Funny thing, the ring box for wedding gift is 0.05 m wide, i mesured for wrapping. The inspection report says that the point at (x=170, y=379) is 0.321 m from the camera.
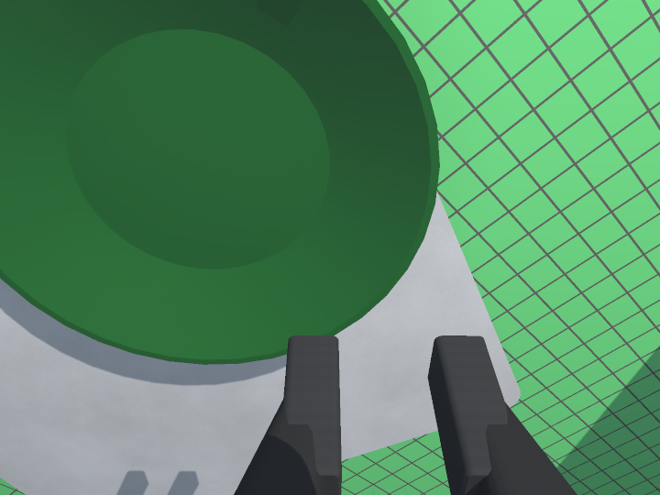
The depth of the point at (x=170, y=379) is 0.321 m.
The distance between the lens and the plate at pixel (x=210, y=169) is 0.238 m.
